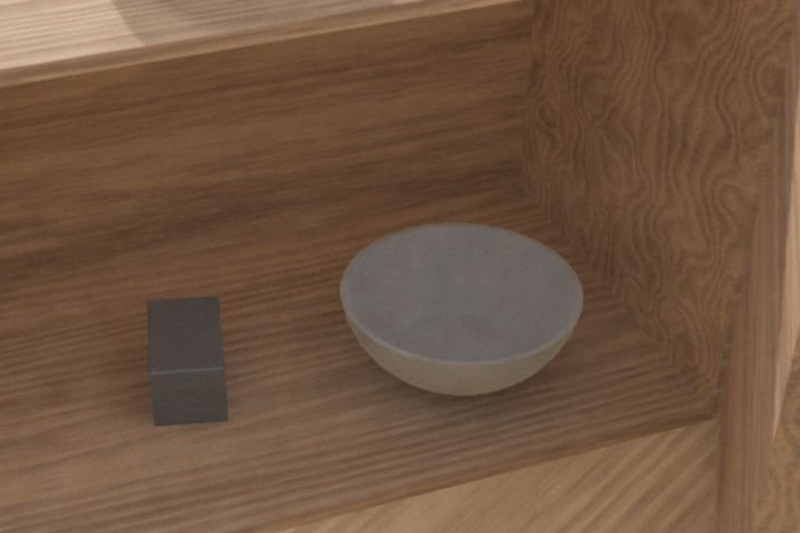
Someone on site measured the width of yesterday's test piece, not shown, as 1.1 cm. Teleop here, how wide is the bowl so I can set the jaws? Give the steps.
Distance ≈ 69.9 cm
Edges: (344, 309), (581, 309)
Size in pixels = 581 - 344 = 237 px
Focal length ≈ 1530 px
Actual size = distance · size in pixels / focal length = 69.9 · 237 / 1530 = 10.8 cm
